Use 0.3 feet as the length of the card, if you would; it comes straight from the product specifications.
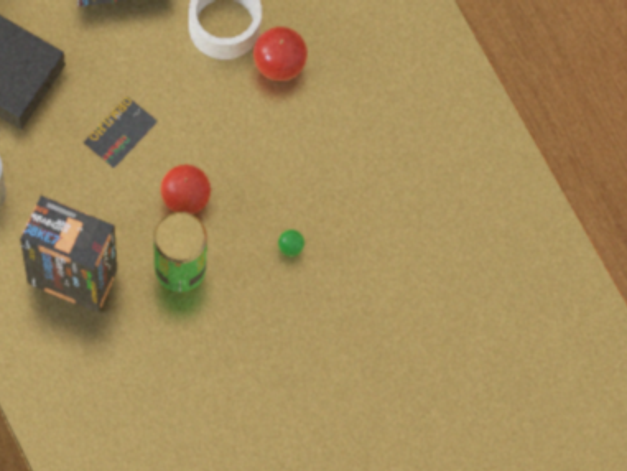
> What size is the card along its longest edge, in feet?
0.3 feet end to end.
